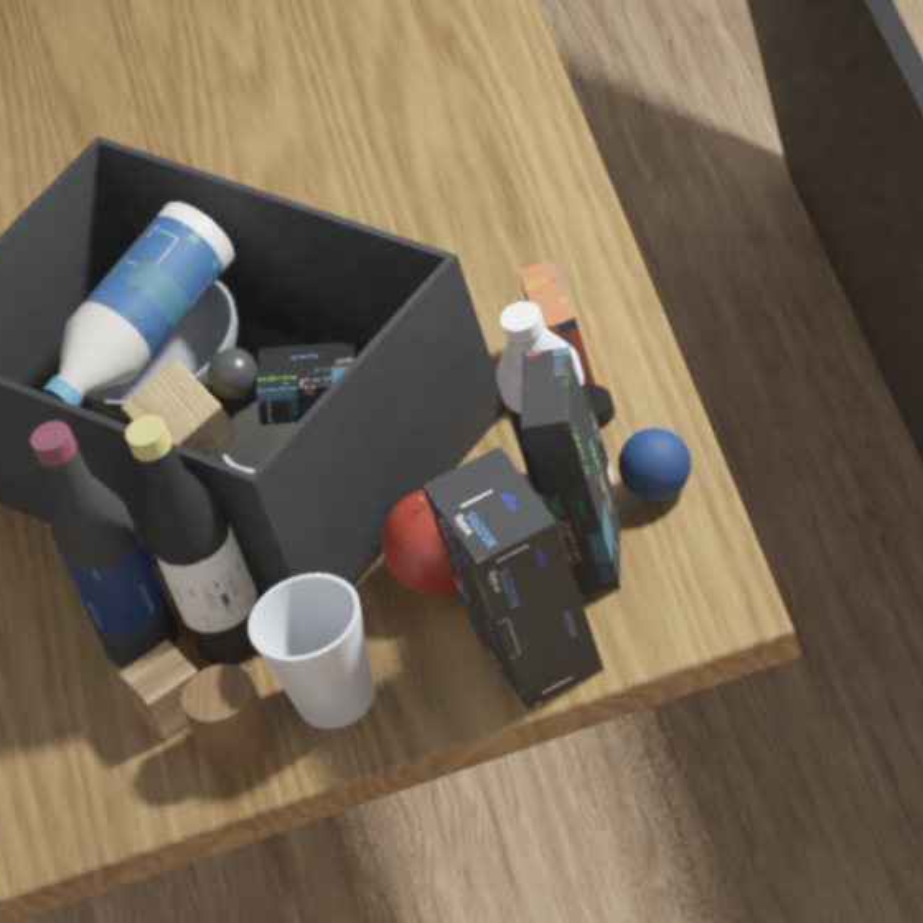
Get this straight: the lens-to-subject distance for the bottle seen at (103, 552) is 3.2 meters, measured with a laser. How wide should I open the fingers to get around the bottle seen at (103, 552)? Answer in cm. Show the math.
Depth ~ 320.0 cm (your figure)
Edge pixels: (61, 556), (133, 524)
Size in the image = sqrt((133 - 61)**2 + (556 - 524)**2) = 79 px
Focal length ~ 3840 px
Real size = depth * size in the image / focal length = 320.0 * 79 / 3840 = 6.6 cm
